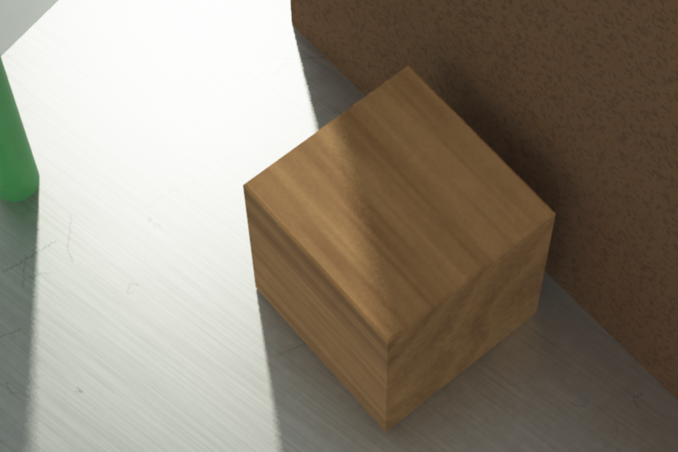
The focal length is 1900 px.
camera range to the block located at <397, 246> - 15 inches
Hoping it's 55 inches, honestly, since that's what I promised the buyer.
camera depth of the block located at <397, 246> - 15 inches
